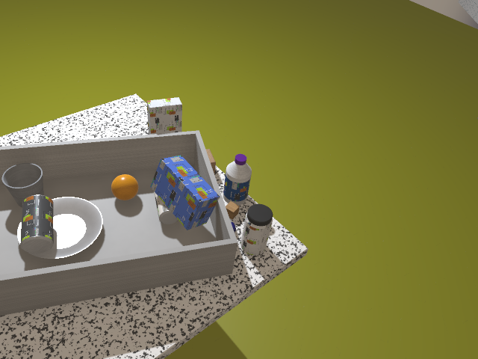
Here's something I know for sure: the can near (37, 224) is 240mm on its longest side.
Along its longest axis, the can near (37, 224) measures 240mm.
